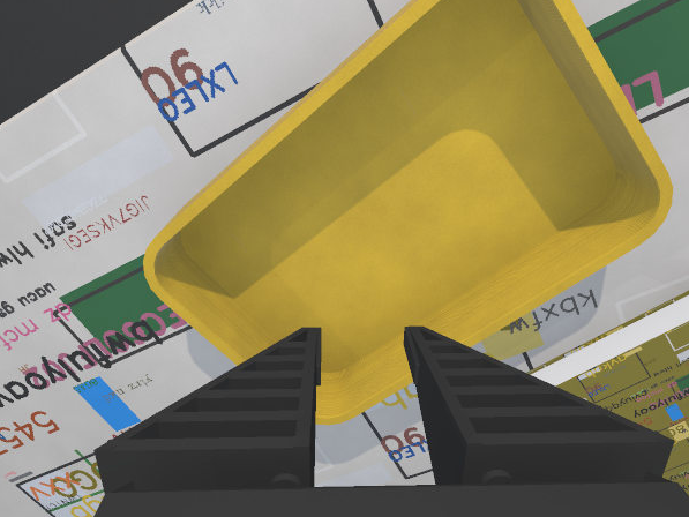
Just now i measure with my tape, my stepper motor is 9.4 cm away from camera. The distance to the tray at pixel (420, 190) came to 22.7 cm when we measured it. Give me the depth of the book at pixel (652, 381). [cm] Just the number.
25.6
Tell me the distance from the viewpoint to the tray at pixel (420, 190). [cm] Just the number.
22.7
